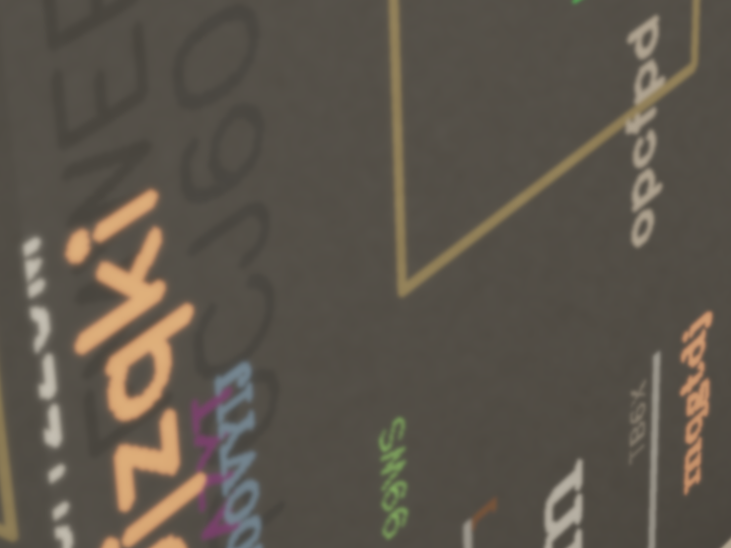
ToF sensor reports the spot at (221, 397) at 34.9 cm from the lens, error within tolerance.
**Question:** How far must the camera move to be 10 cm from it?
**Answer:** 24.9 cm.

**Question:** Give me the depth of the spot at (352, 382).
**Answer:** 37.3 cm.

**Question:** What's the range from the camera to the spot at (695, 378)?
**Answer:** 45.9 cm.

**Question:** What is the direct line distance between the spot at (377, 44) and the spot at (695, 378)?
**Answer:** 12.5 cm.

